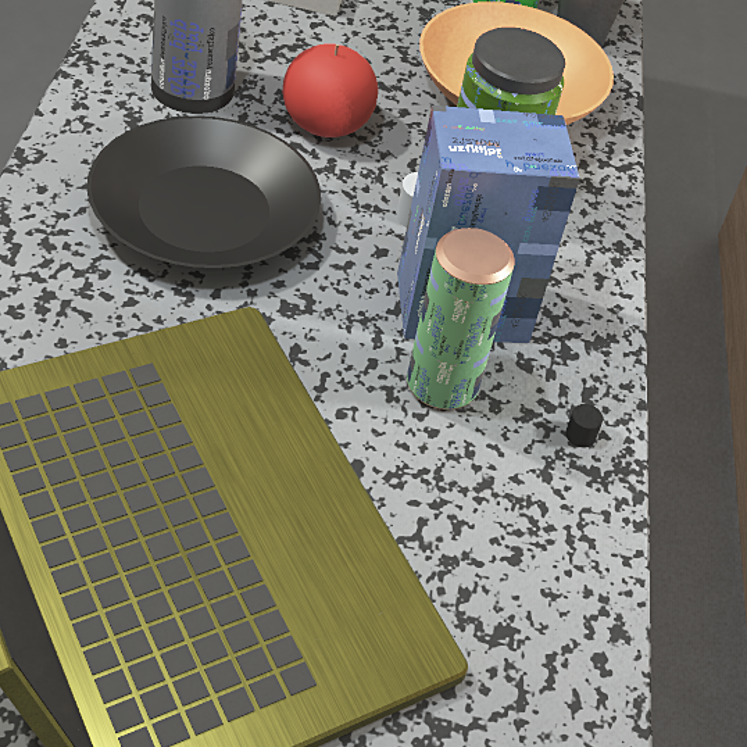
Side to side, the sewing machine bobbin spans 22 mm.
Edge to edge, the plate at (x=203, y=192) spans 175 mm.
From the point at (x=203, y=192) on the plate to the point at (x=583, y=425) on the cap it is 360 mm.
